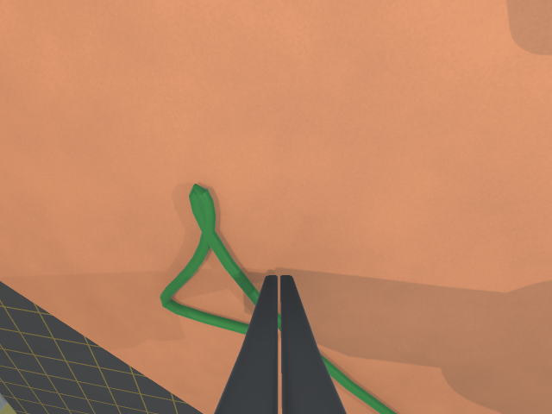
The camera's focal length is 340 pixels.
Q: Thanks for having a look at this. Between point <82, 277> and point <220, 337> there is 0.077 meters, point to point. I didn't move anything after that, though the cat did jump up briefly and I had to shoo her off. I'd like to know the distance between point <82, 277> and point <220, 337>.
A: 0.077 meters
